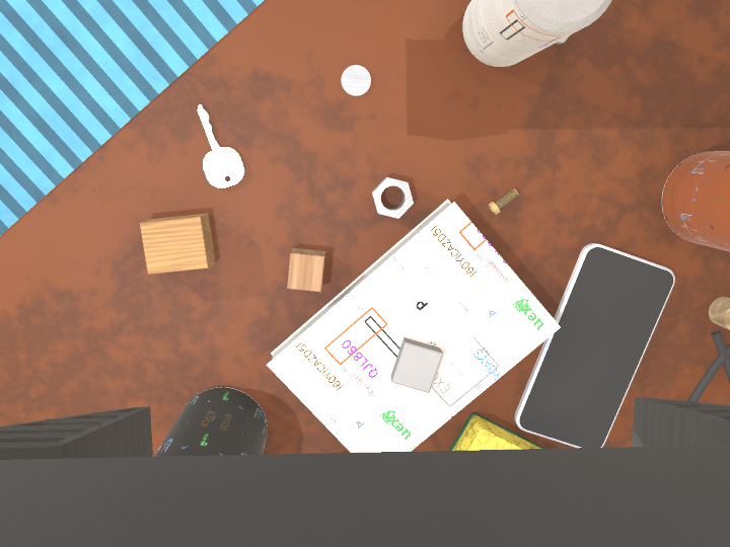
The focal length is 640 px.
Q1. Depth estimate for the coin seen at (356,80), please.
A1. 439 mm

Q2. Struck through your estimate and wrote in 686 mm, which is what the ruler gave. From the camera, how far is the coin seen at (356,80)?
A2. 686 mm

